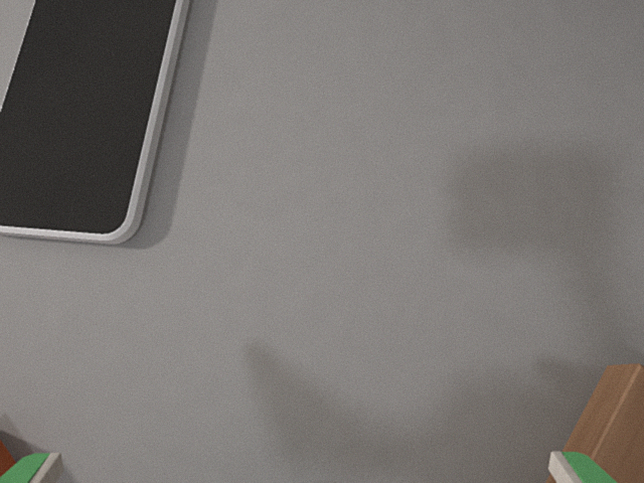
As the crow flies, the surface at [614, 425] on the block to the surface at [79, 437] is 16.6 centimetres.
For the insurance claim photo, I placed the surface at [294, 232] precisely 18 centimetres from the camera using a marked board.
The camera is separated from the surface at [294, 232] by 18 centimetres.
